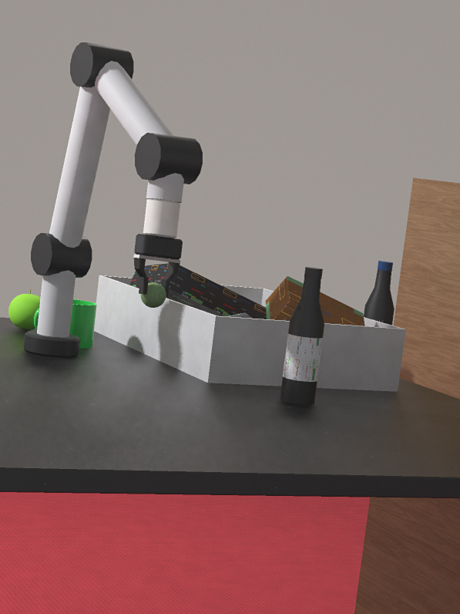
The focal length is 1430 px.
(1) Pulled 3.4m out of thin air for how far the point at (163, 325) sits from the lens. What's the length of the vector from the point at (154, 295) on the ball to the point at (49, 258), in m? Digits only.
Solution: 0.31
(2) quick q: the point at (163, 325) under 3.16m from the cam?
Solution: Yes.
